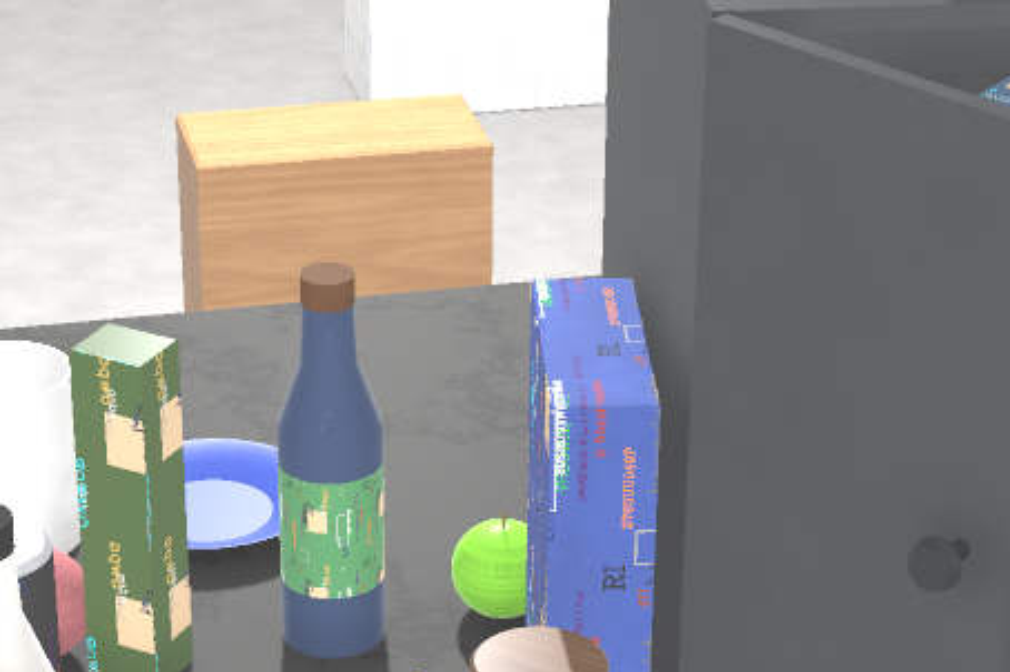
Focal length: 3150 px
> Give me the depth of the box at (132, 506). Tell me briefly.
Depth: 173 cm.
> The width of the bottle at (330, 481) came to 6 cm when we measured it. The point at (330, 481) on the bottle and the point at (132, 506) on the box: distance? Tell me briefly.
I get 12 cm.
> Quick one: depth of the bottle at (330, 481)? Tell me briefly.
It's 185 cm away.
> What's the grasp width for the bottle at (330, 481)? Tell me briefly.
6 cm wide.
